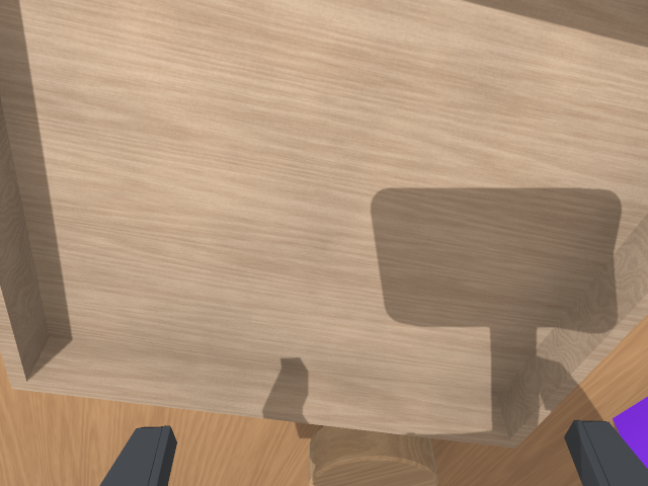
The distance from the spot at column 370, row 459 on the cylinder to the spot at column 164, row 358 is 10.3 cm.
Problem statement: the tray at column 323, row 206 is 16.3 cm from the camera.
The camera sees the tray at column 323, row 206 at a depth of 16.3 cm.
